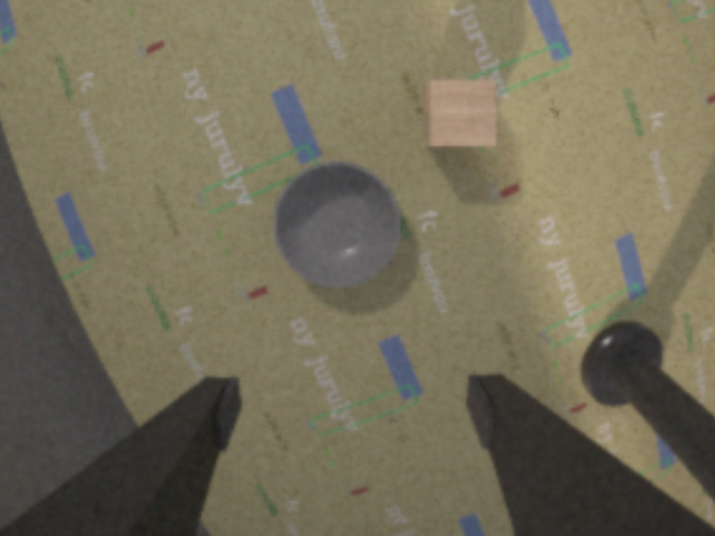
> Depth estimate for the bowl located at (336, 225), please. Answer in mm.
441 millimetres.
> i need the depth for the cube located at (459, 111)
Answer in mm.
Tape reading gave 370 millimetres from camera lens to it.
370 millimetres.
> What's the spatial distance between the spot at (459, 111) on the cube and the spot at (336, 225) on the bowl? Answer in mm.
144 millimetres.
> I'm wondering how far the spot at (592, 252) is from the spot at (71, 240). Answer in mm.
504 millimetres.
